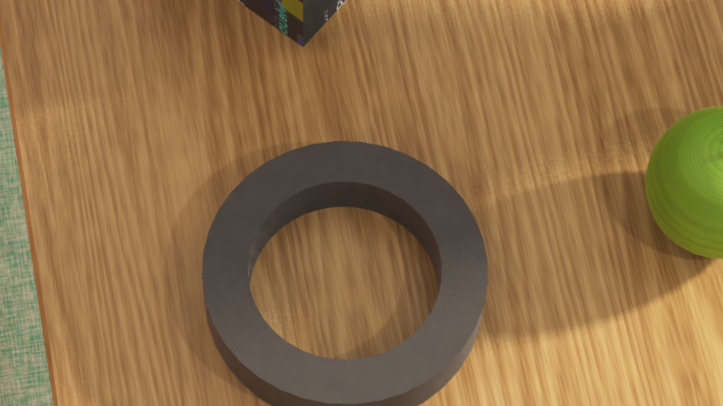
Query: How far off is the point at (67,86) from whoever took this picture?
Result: The depth is 936 mm.
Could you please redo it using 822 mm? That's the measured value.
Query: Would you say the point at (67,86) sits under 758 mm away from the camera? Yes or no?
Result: No
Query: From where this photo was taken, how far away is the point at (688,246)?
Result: 778 mm.
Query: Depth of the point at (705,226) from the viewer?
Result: That's 764 mm.
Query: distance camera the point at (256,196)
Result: It's 782 mm away.
